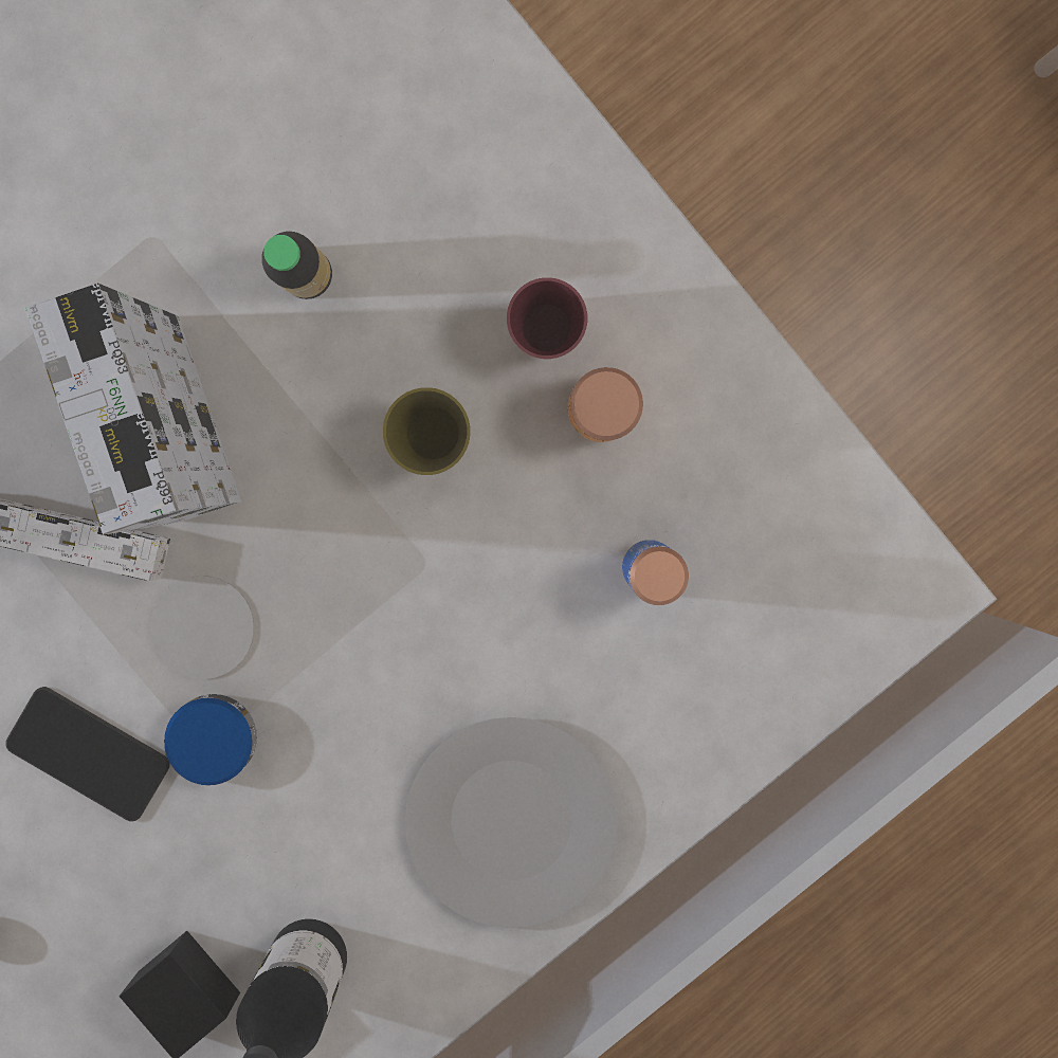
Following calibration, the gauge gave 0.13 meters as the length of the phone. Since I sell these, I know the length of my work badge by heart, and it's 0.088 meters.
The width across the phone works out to 0.06 meters.
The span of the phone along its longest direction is 0.13 meters.
